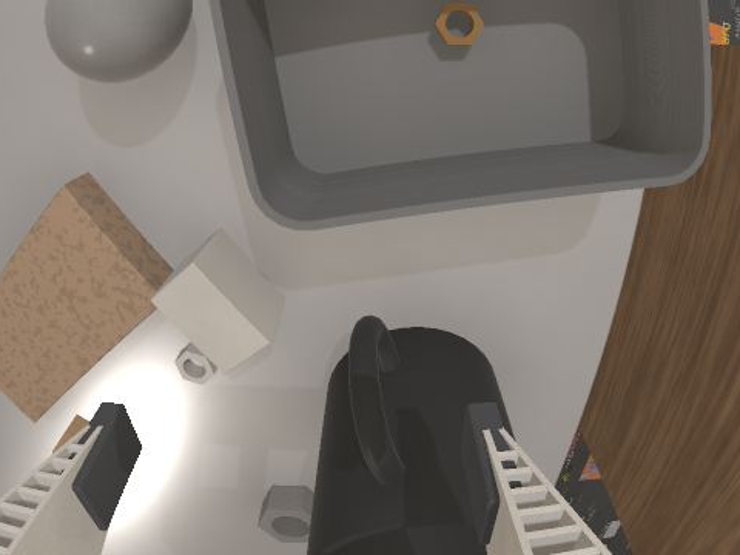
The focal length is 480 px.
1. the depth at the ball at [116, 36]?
0.126 m.
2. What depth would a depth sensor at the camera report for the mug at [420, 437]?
0.164 m.
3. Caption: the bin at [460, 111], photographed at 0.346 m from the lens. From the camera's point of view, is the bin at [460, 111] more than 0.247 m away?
Yes.
